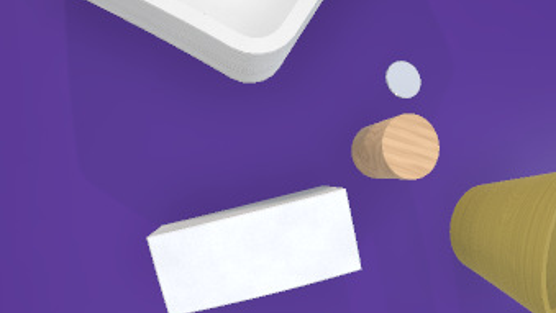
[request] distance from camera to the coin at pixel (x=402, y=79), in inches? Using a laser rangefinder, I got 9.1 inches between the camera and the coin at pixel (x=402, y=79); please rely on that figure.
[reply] 9.1 inches
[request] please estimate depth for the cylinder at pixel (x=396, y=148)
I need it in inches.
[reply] 7.1 inches
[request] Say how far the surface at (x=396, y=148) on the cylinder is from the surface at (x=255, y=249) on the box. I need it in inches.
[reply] 3.2 inches
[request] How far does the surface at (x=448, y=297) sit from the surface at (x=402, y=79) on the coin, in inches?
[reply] 5.7 inches
